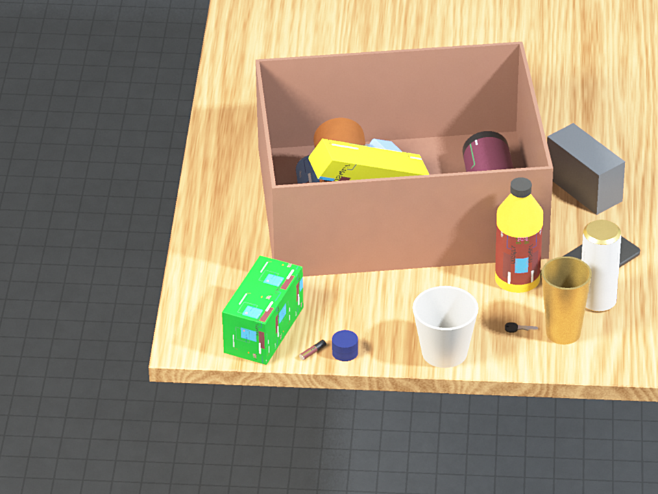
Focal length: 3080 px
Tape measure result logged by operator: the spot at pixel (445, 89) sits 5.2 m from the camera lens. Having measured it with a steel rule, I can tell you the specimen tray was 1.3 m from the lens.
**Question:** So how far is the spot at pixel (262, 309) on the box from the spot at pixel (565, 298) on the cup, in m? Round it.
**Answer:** 0.5

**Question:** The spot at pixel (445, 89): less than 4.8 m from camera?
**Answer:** No

